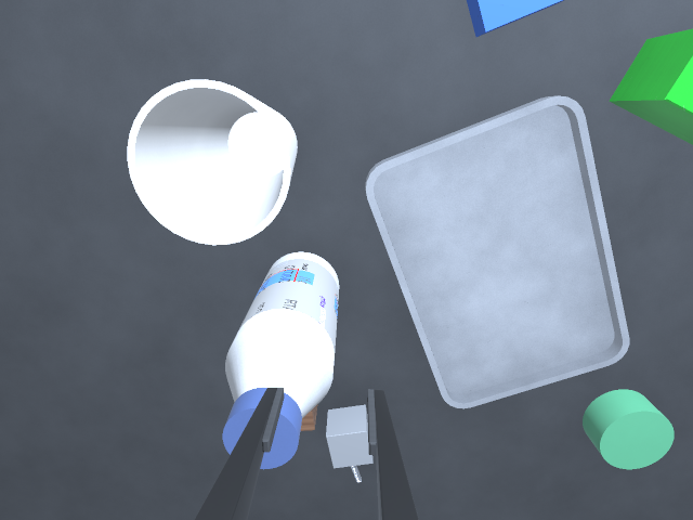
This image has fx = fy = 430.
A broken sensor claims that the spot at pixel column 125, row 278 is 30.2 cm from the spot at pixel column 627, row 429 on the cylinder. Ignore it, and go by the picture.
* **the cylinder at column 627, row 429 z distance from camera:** 32.4 cm
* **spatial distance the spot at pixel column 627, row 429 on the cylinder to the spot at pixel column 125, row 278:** 38.8 cm
